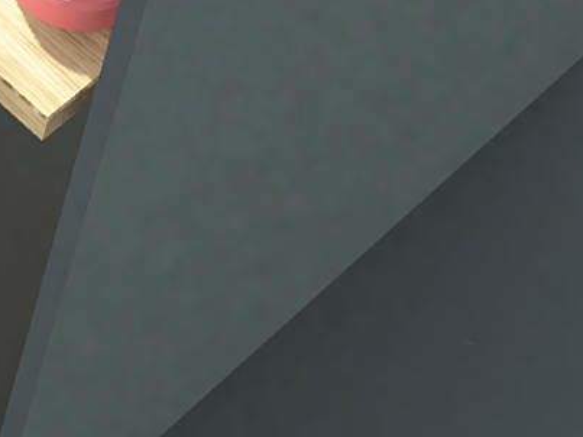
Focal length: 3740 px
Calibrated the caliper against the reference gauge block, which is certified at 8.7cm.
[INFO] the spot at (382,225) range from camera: 351cm.
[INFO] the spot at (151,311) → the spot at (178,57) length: 48cm.
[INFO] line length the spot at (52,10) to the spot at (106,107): 14cm.
